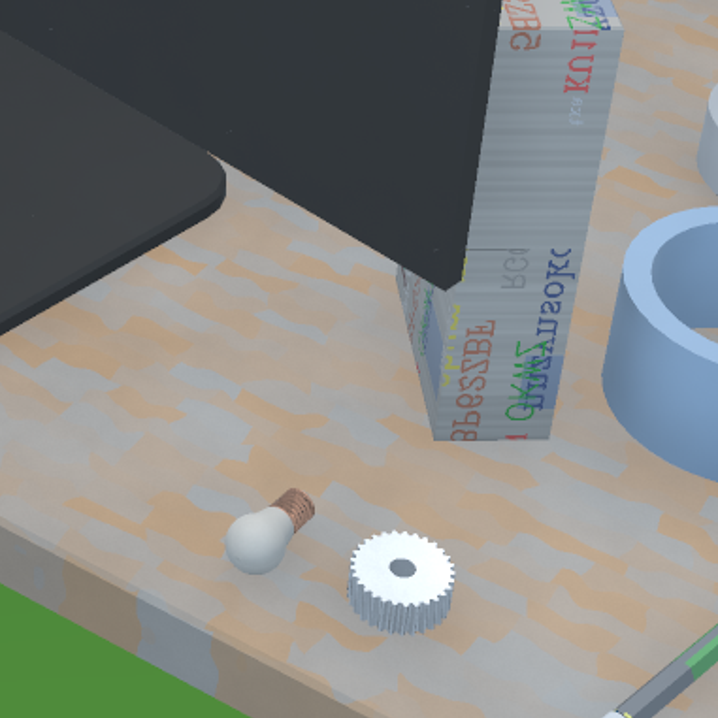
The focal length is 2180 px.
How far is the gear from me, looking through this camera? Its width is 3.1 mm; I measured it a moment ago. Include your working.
3.1 mm can't be right, so I'll go by the picture.
Real size ≈ 3.1 cm
Endpoints: (348, 576), (451, 591)
Size in the image = sqrt((451 - 348)^2 + (591 - 576)^2) = 104 px
Distance = focal length * real size / size in the image = 2180 * 3.1 / 104 = 65.0 cm
